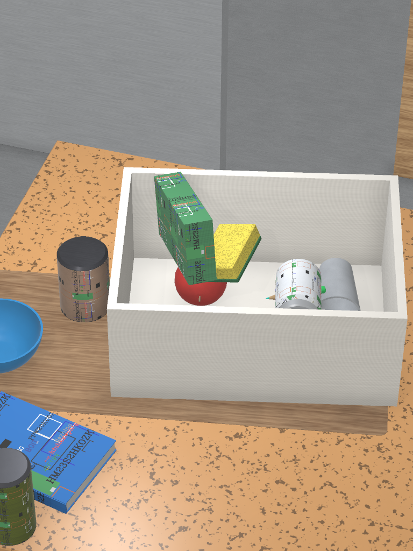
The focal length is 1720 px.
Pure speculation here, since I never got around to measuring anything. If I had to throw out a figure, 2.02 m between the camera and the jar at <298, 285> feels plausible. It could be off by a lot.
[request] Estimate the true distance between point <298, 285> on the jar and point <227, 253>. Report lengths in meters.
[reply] 0.14
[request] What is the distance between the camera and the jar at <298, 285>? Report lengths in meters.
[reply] 2.37
